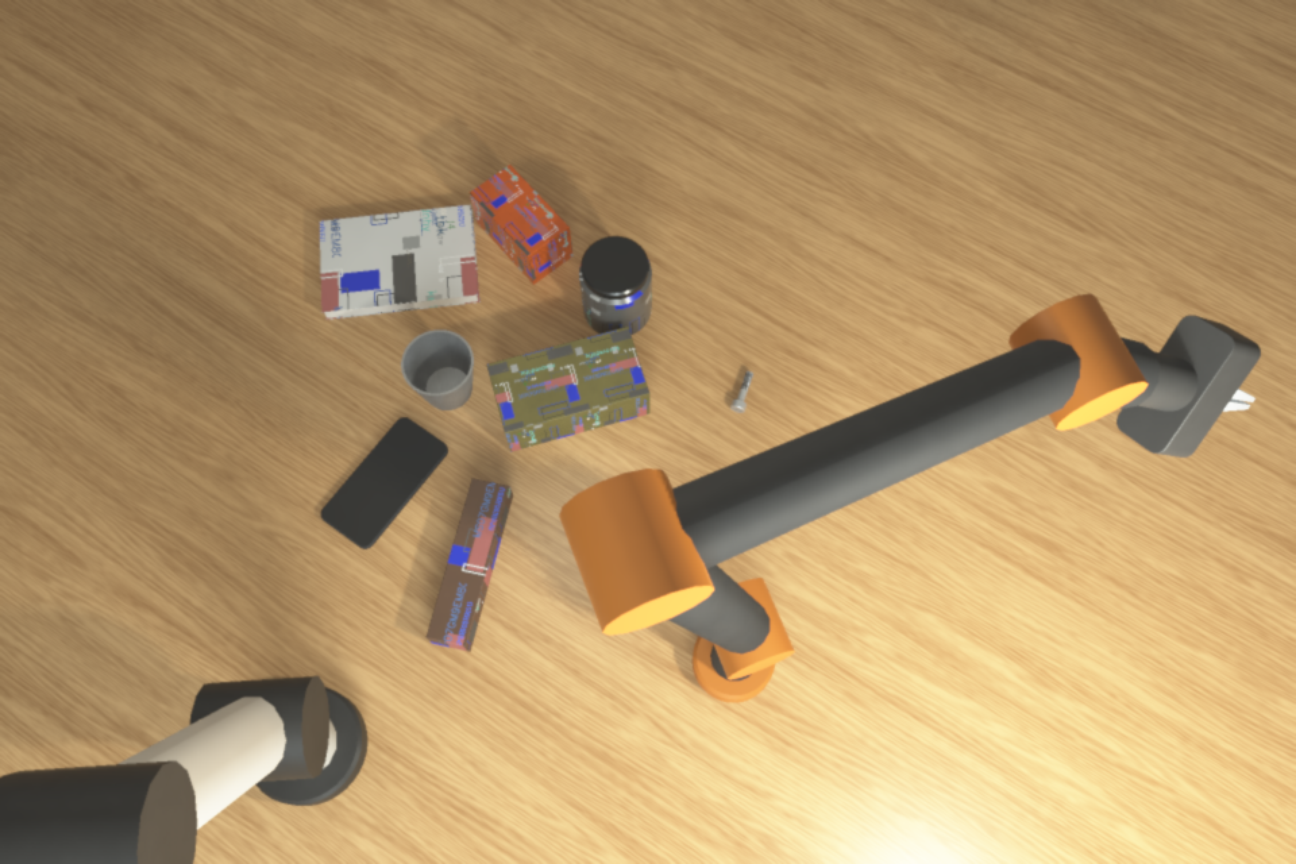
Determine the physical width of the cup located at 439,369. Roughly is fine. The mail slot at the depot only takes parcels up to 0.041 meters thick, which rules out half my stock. Approx. 0.1 meters
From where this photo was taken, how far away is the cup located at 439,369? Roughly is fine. Approx. 1.4 meters
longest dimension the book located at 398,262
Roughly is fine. Approx. 0.2 meters
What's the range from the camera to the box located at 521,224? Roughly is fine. Approx. 1.4 meters
